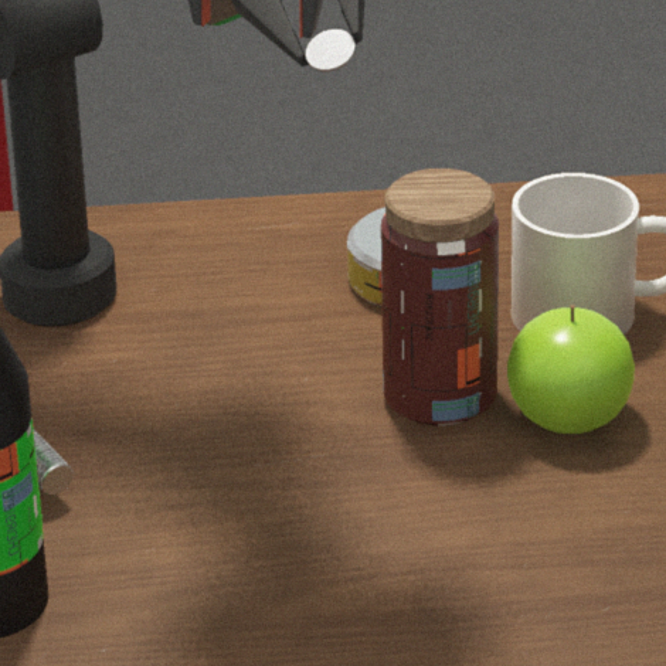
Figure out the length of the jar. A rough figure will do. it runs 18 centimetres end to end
18 centimetres
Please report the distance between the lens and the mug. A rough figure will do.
around 171 centimetres
